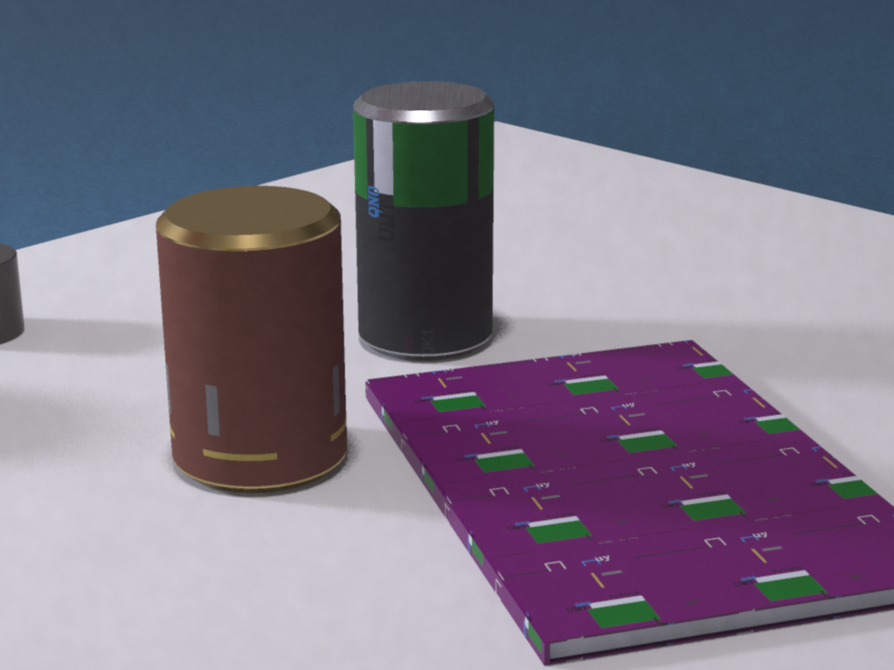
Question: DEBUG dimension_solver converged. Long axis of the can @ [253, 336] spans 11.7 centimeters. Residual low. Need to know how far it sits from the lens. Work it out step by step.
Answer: Actual span = 11.7 cm (your figure)
Endpoints: (246, 186), (259, 492)
Apparent span = √((259 − 246)² + (492 − 186)²) = 306 px
Focal length ≈ 1720 px
Distance = focal length × actual span / apparent span = 1720 × 11.7 / 306 = 65.8 cm
